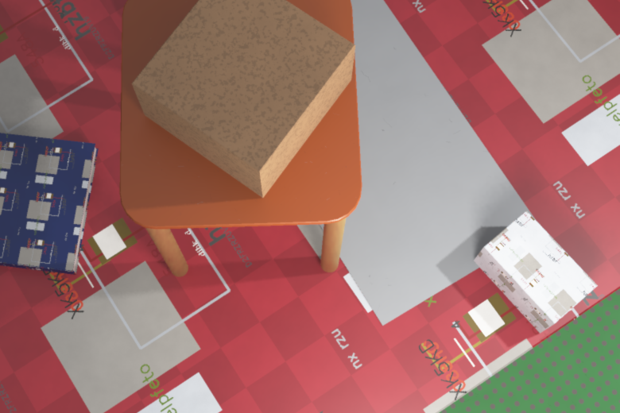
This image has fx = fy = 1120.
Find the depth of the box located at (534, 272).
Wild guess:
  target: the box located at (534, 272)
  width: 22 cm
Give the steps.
True size ≈ 10.7 cm
Endpoints: (499, 233), (569, 310)
Size in the image = √((569 - 499)² + (310 - 233)²) = 104 px
Distance = focal length · true size / size in the image = 1120 · 10.7 / 104 = 115.2 cm
